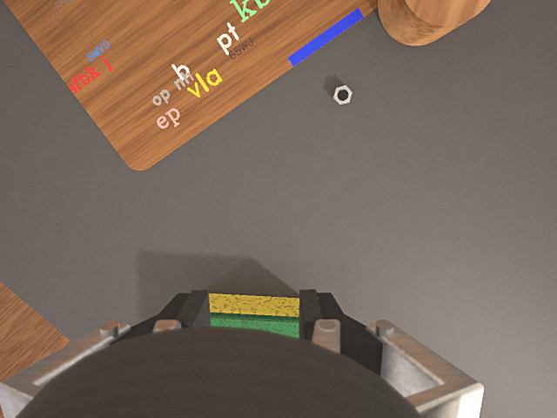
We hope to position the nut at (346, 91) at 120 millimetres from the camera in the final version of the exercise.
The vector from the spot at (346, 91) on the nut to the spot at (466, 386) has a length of 160 millimetres.
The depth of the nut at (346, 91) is 186 millimetres.
